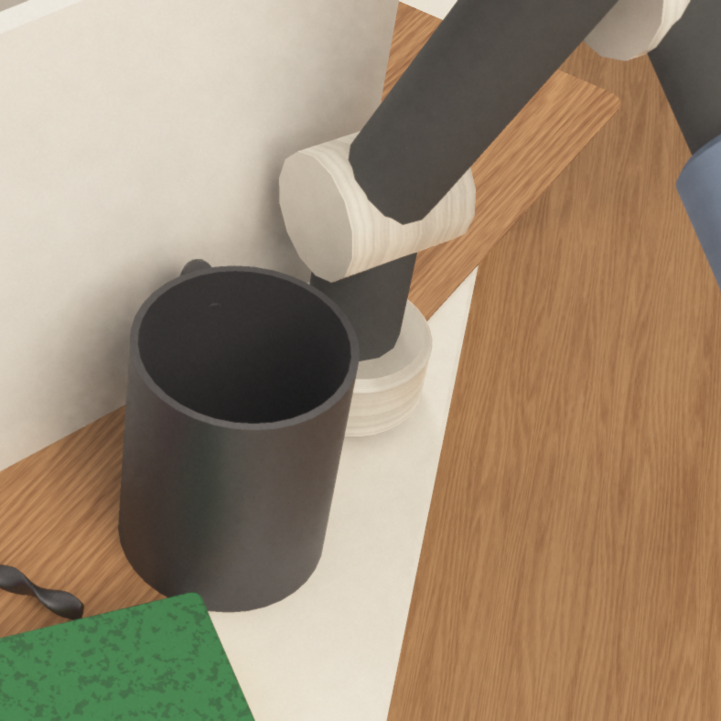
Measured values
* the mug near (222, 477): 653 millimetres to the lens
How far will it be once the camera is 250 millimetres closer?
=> 403 millimetres.
